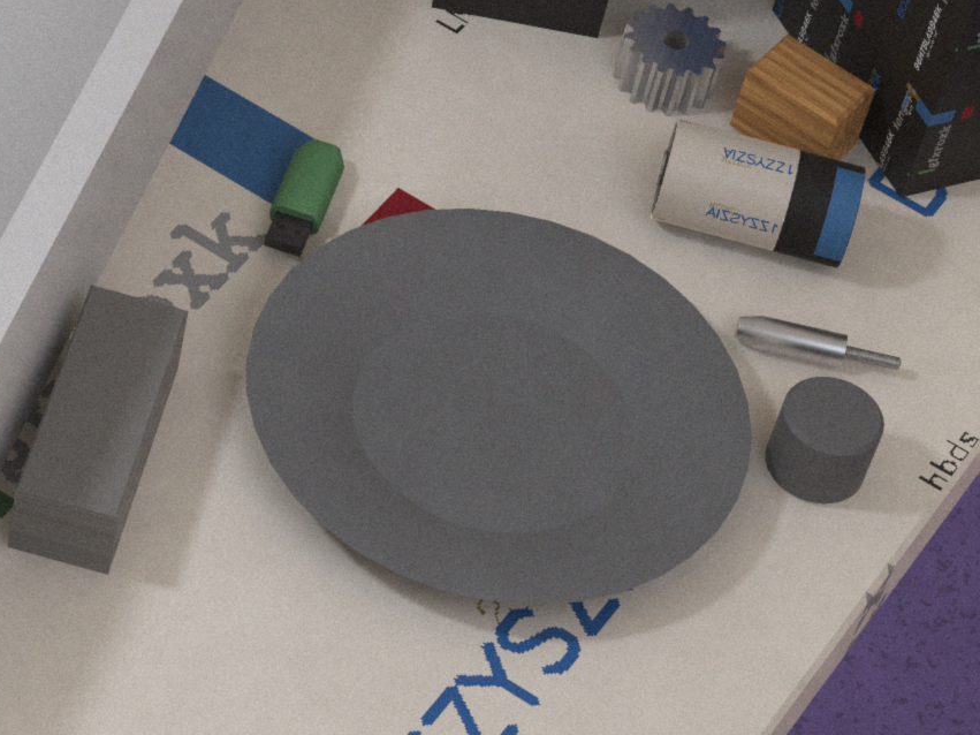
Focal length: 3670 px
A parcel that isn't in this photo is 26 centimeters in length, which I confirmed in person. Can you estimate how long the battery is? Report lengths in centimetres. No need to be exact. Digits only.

6

